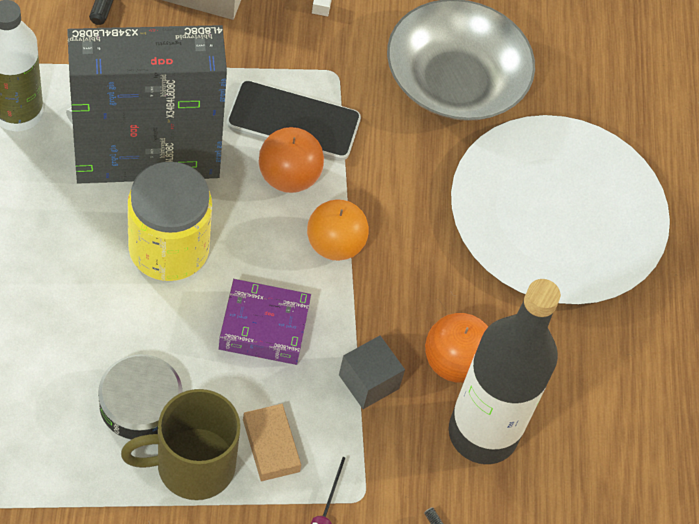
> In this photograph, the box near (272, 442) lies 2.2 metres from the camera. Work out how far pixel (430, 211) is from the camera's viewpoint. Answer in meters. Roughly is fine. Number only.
2.5
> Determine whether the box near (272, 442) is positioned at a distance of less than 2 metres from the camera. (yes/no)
no
